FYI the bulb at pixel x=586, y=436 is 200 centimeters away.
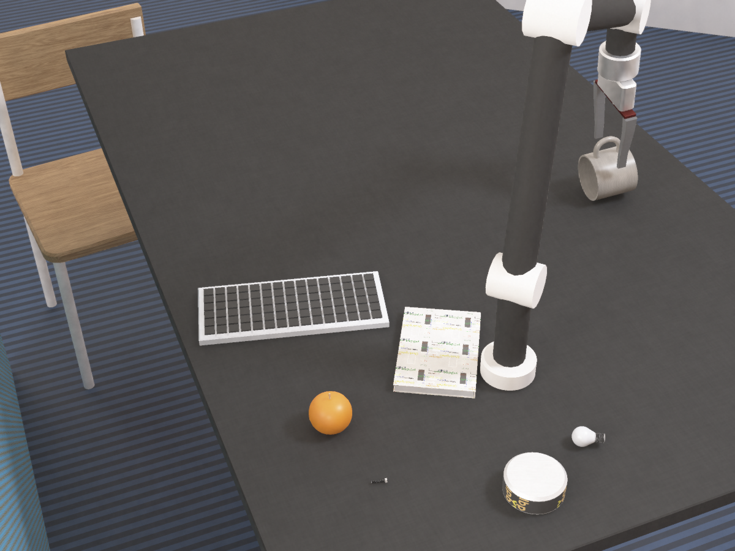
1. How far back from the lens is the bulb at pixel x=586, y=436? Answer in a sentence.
The z-distance from the camera to the bulb at pixel x=586, y=436 is 200 centimeters.
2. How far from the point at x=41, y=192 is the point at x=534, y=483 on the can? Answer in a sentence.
The 3D distance between the point at x=534, y=483 on the can and the point at x=41, y=192 comes to 238 centimeters.
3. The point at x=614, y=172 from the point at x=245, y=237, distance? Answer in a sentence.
From the point at x=614, y=172 to the point at x=245, y=237 it is 87 centimeters.
